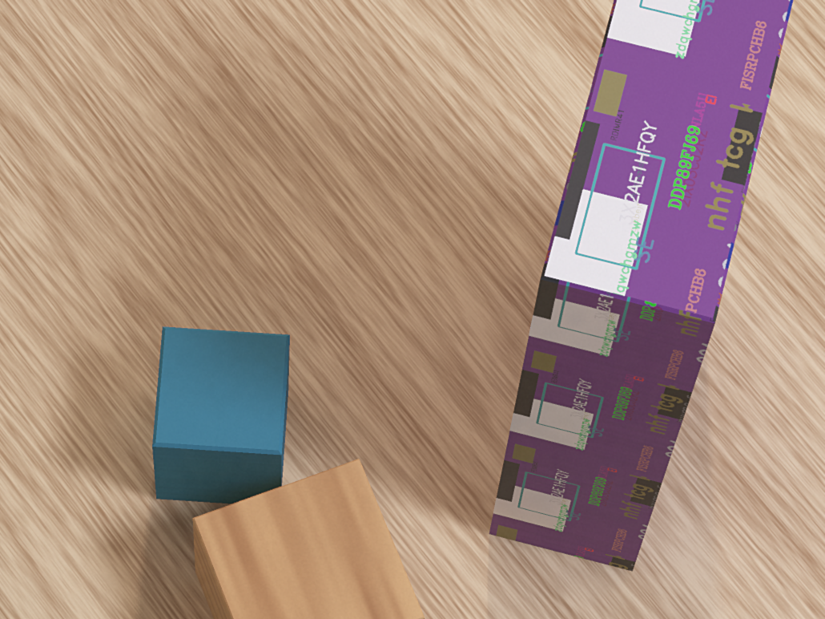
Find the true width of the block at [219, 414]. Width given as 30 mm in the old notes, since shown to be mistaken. around 34 mm
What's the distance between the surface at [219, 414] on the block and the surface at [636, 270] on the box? around 167 mm
